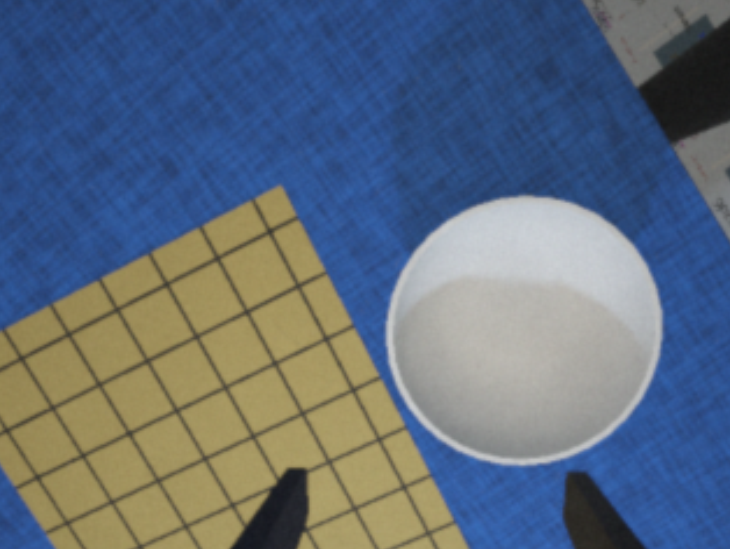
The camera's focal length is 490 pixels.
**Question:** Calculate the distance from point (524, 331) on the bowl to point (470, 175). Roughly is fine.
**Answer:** 9 cm

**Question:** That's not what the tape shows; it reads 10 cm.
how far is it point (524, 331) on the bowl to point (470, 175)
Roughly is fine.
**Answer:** 10 cm

